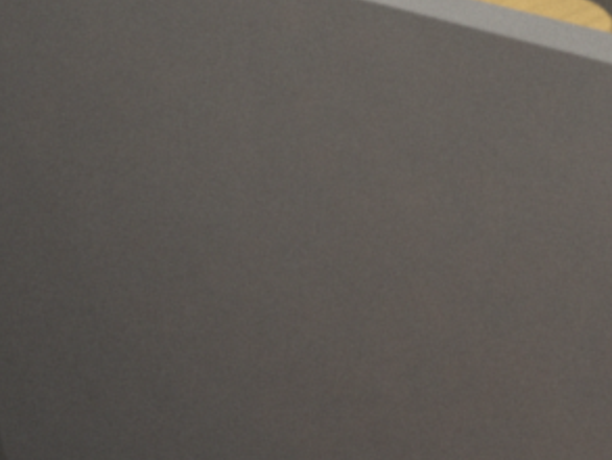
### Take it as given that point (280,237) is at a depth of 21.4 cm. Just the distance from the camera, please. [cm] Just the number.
21.4

